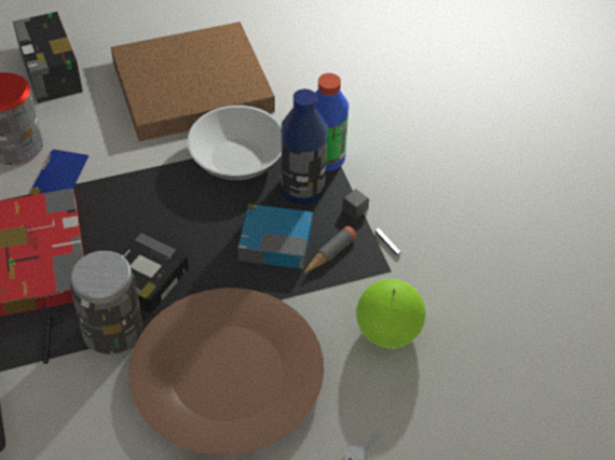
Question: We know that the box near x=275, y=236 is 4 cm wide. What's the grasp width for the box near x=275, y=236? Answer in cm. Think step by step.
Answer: Actual size ≈ 4.0 cm (from the question)
No estimate is needed, so the answer is 4.0 cm.
